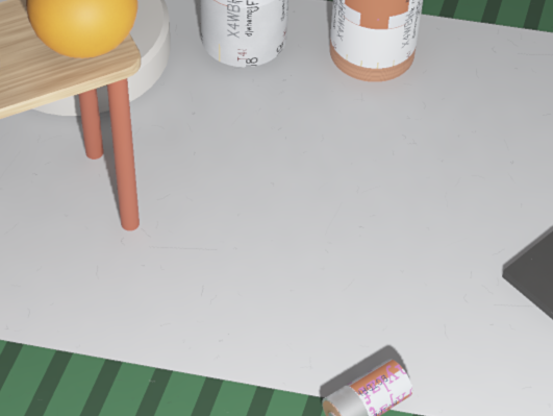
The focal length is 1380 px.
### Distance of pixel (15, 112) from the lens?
794 mm

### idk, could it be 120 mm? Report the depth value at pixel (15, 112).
794 mm

